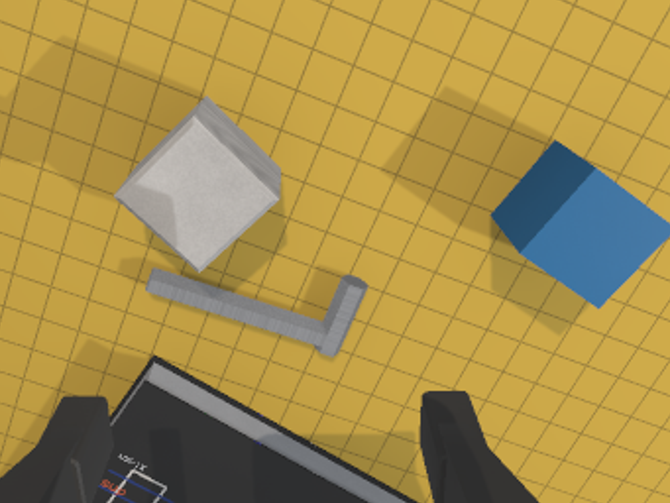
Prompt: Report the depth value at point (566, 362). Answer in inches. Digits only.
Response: 9.4

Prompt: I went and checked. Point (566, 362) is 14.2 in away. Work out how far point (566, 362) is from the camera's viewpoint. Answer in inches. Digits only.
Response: 14.2

